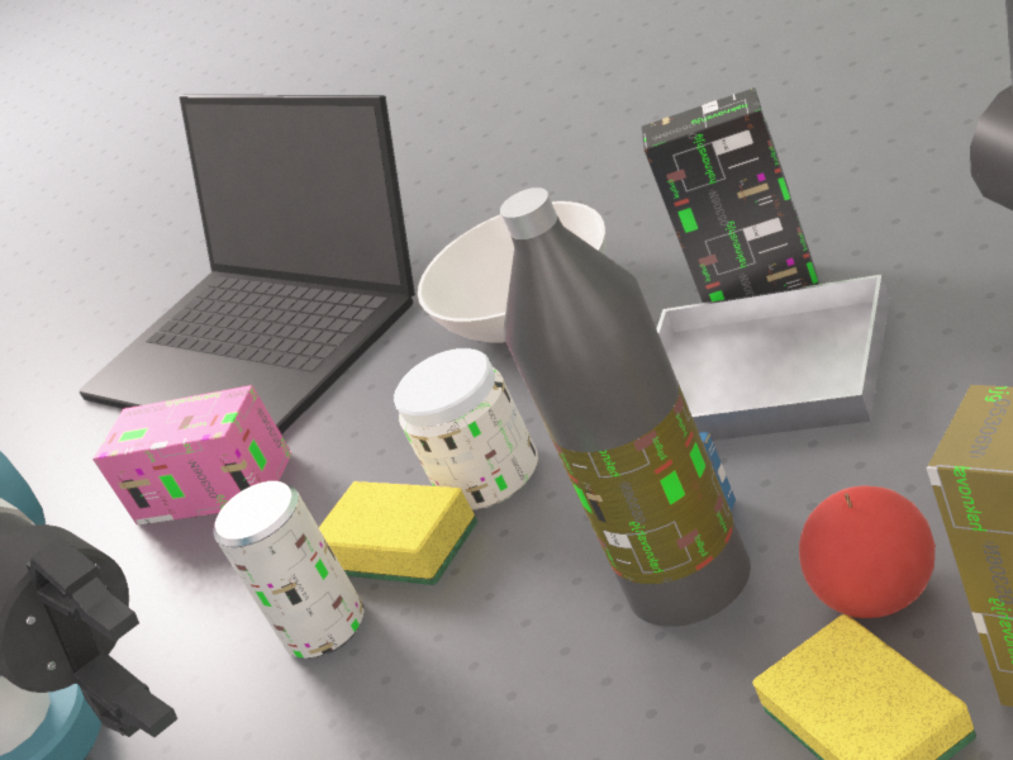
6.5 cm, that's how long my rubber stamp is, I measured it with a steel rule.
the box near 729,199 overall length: 16 cm
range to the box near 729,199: 131 cm
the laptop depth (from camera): 170 cm
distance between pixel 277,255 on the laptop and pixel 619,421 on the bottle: 77 cm
